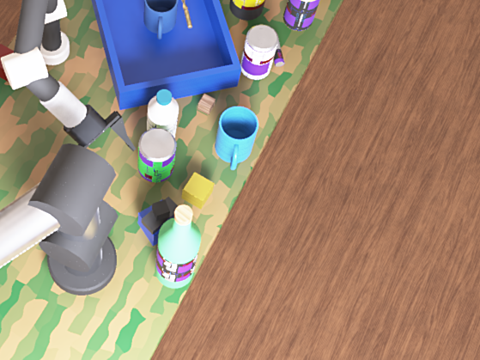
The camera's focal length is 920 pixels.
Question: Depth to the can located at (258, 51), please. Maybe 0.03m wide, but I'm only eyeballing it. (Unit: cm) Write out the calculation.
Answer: Actual span ≈ 6.2 cm
Edge pixels: (244, 48), (273, 55)
Span in the image = √((273 − 244)² + (55 − 48)²) = 30 px
Distance = focal length × actual span / span in the image = 920 × 6.2 / 30 = 190.1 cm
